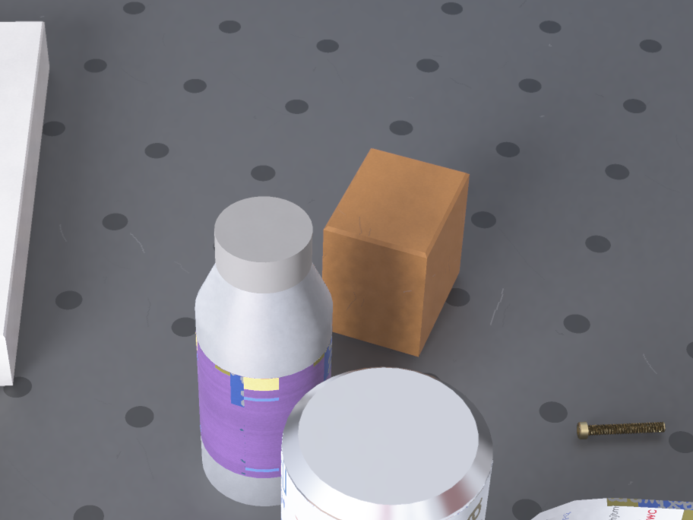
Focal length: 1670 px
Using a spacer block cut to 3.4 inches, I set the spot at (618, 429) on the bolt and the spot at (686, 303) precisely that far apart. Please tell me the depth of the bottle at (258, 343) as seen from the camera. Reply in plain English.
The camera is 22.6 inches from the bottle at (258, 343).
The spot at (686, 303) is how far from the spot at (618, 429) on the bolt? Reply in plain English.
Straight line: 3.4 inches.
